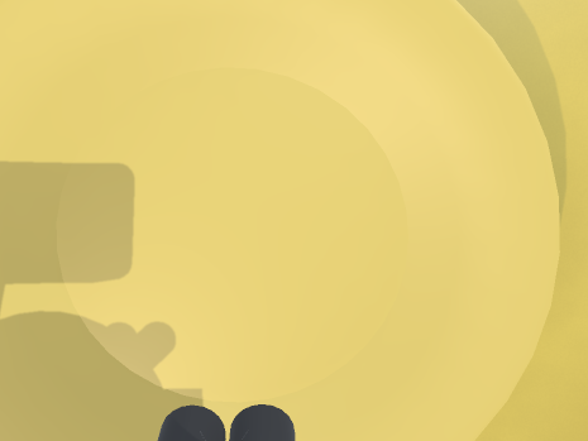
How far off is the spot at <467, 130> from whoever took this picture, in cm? 25
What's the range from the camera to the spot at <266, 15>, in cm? 24
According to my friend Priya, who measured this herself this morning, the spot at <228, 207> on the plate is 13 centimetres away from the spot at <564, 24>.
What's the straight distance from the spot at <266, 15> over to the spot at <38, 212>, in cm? 10
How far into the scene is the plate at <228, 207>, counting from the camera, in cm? 25
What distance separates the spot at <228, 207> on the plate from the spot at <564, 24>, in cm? 13
